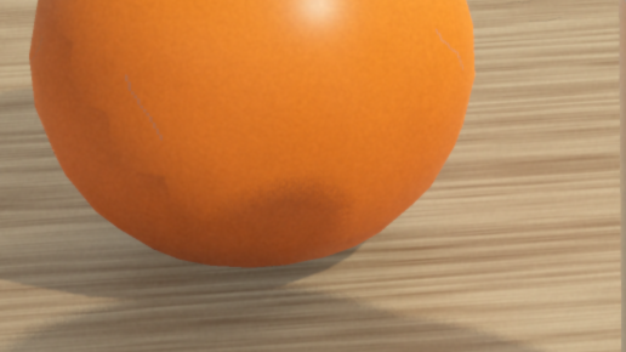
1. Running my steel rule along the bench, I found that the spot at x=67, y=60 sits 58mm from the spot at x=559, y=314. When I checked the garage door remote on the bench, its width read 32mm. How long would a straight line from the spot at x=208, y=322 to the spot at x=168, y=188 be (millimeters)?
I get 18mm.
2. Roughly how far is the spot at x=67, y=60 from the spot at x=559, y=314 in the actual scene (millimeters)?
The stated value is 58mm.
